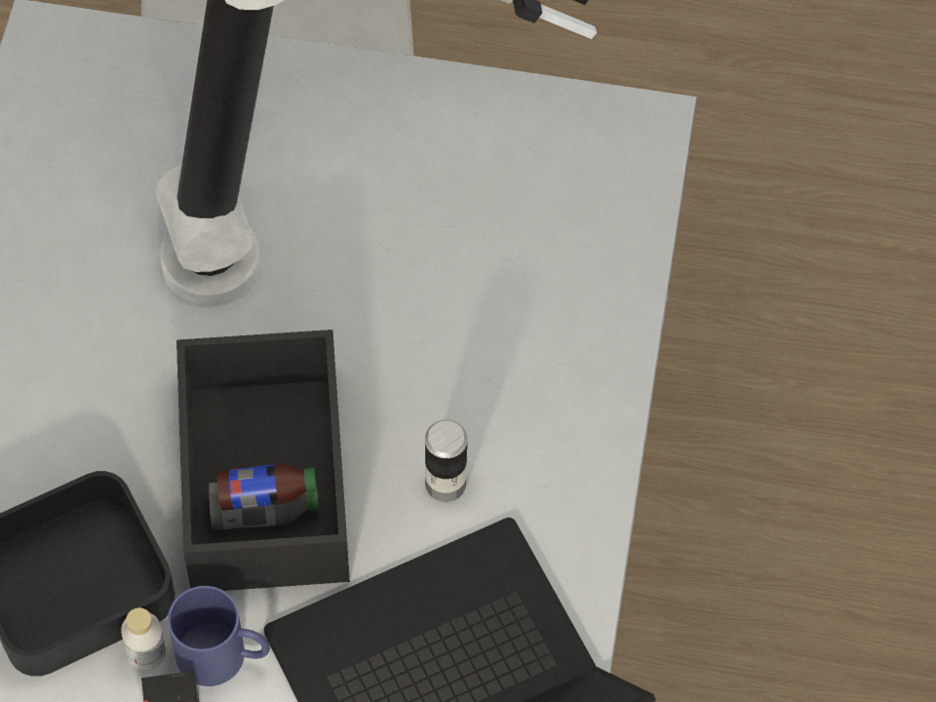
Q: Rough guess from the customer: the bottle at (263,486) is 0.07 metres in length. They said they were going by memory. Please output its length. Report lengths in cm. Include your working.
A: Depth ≈ 324.6 cm
Edges: (219, 491), (316, 479)
Span in pixels = √((316 - 219)² + (491 - 479)²) = 98 px
Focal length ≈ 2610 px
True span = depth × span in pixels / focal length = 324.6 × 98 / 2610 = 12.2 cm
